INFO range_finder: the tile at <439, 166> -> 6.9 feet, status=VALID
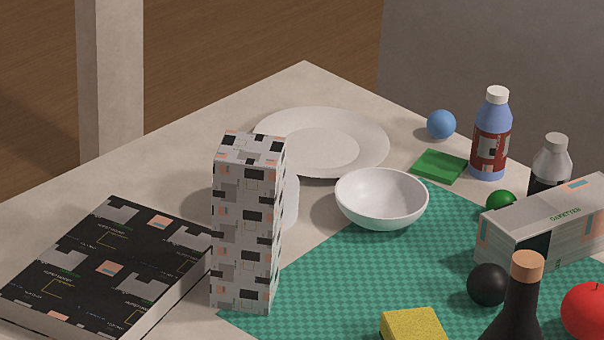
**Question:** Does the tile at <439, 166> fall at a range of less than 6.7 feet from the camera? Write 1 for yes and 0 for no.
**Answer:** 0

